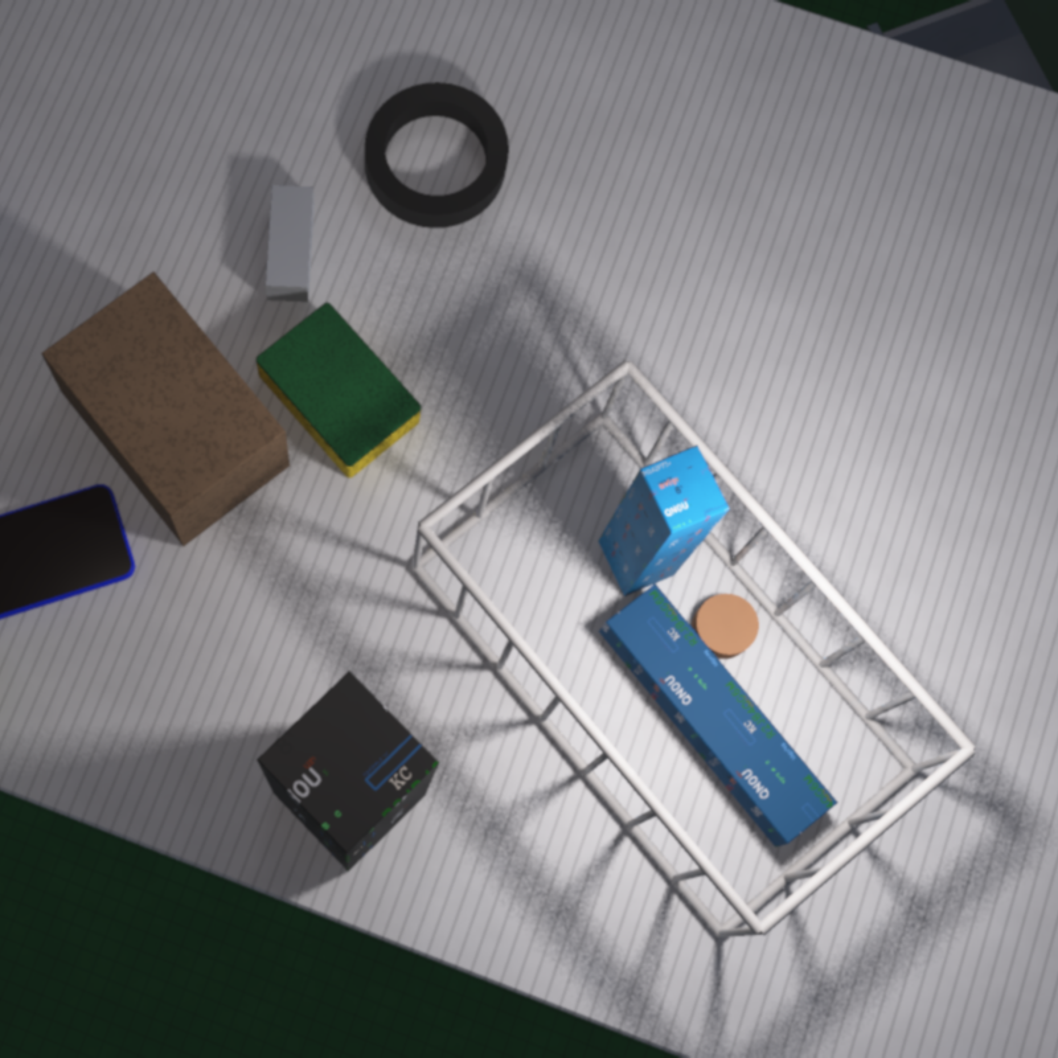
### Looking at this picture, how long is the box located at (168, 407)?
6.4in.

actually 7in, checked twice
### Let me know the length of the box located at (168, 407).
7in.

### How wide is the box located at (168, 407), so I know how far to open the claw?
4.3in.

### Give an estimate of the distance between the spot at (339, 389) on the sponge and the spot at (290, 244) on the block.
5.1in.

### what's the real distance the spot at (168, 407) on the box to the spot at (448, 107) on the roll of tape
14.2in.

